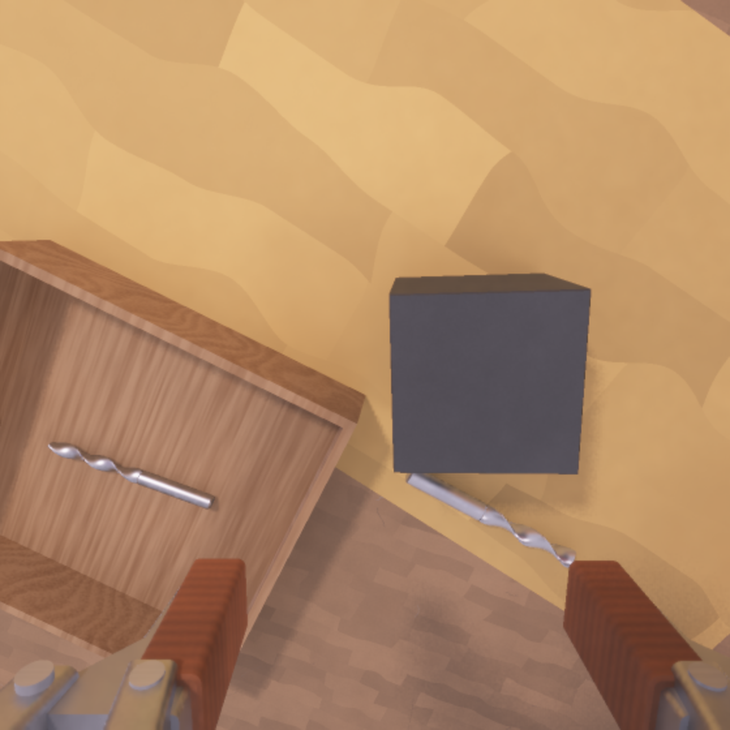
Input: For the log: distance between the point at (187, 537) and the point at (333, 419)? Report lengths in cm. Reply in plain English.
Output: Estimated: 10.8 centimeters.
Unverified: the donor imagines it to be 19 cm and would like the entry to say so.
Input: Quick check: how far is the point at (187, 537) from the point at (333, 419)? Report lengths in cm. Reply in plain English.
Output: ~10.8 centimeters
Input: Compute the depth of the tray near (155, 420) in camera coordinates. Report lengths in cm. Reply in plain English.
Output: It's 22.5 centimeters away.
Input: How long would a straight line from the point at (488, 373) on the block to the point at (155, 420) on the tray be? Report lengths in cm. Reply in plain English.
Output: About 14.9 centimeters apart.
